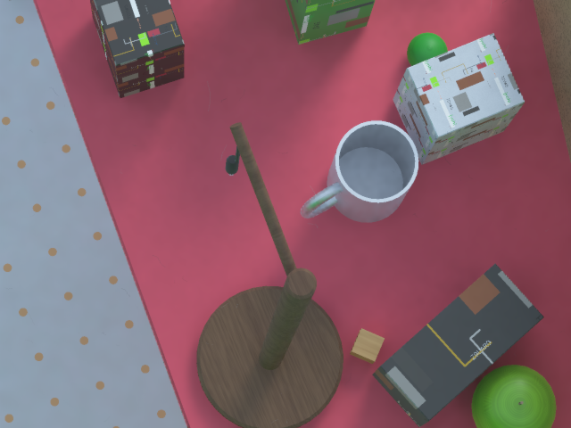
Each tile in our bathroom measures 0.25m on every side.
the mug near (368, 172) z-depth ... 1.88m
